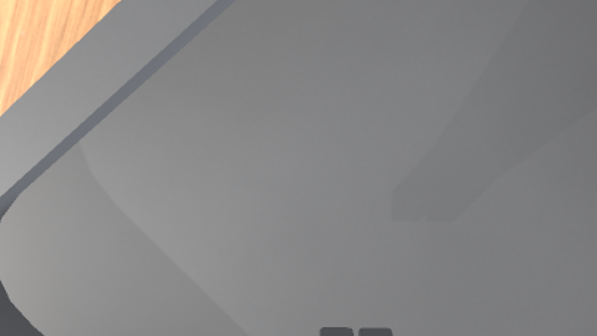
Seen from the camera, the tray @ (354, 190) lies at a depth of 12.5 centimeters.
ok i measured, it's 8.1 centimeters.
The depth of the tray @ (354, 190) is 8.1 centimeters.
